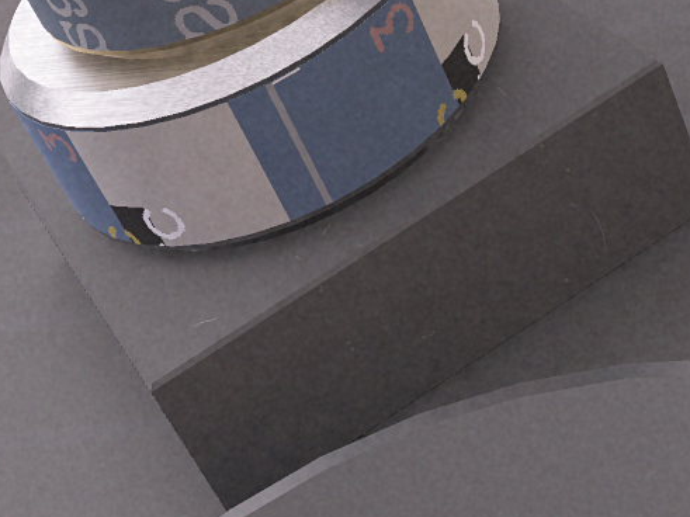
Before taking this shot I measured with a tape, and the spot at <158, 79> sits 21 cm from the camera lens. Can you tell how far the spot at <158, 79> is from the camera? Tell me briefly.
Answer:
The spot at <158, 79> is at a depth of 21 cm.
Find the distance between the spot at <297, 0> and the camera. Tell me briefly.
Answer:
Relative to the camera, the spot at <297, 0> sits at a depth of 20.5 cm.
